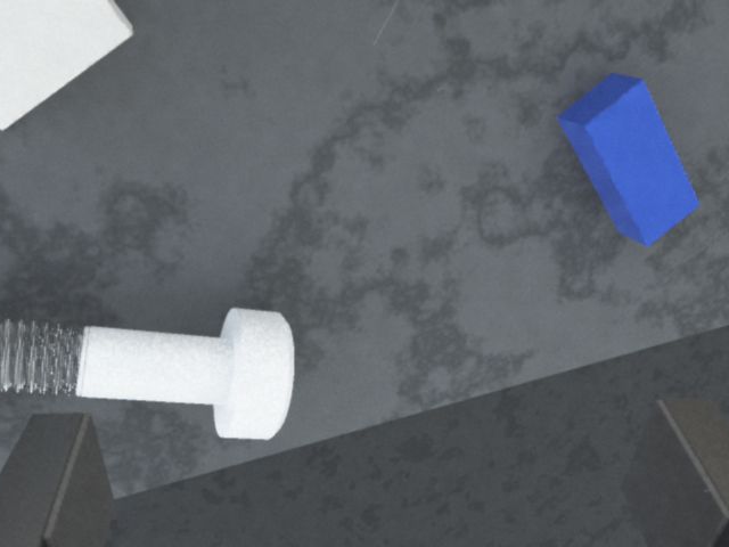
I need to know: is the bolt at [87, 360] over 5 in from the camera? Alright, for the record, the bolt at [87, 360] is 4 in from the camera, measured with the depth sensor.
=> no
